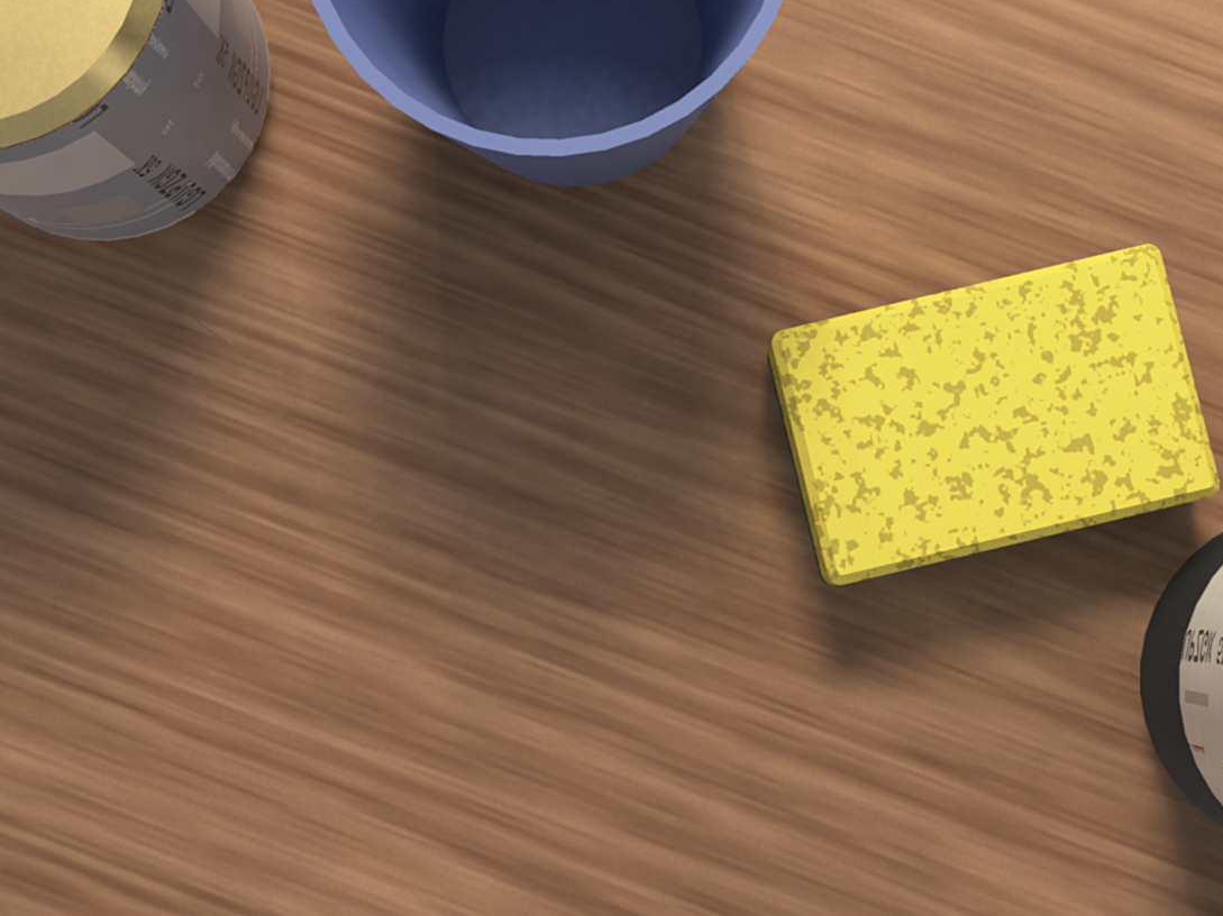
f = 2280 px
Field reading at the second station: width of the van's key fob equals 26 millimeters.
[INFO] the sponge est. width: 55 millimeters
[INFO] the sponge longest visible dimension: 86 millimeters
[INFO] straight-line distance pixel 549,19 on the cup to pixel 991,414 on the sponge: 134 millimeters
